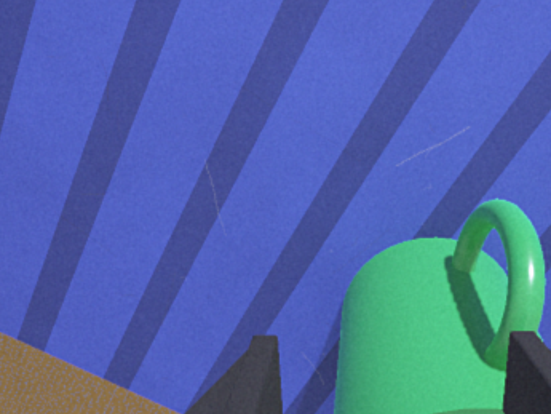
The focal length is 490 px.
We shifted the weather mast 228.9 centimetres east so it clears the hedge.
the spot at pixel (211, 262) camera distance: 23.8 centimetres.
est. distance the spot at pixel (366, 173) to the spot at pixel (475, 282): 6.6 centimetres.
